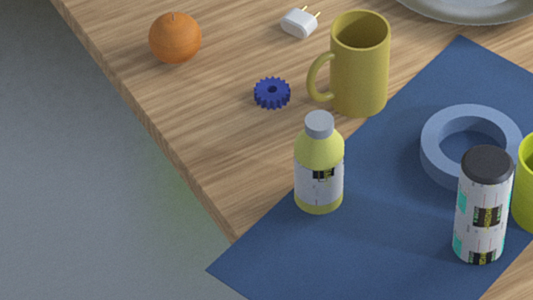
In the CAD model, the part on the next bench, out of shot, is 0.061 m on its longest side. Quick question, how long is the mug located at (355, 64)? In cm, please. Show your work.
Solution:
Distance ≈ 181.2 cm
Edges: (345, 115), (351, 9)
Size in pixels = √((351 − 345)² + (115 − 9)²) = 106 px
Focal length ≈ 1620 px
Physical size = distance × size in pixels / focal length = 181.2 × 106 / 1620 = 11.9 cm
